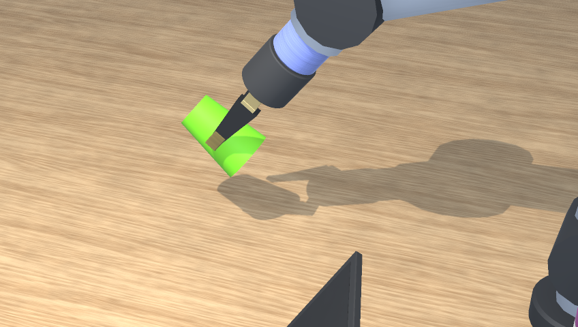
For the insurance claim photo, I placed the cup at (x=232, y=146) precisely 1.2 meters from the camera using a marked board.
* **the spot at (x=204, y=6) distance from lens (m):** 2.03
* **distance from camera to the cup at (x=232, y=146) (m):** 1.2
